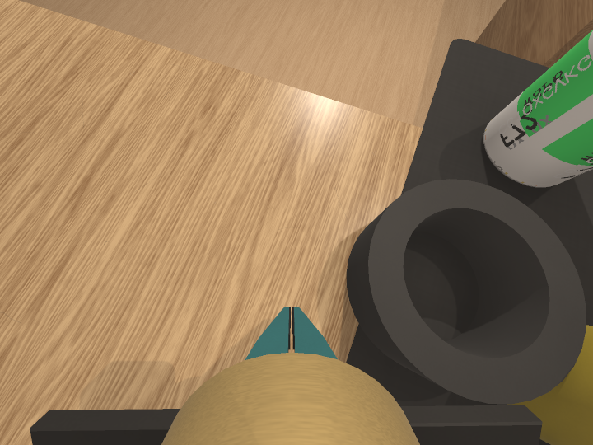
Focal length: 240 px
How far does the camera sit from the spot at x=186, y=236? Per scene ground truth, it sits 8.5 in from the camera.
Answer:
8.5 in, as you mentioned.
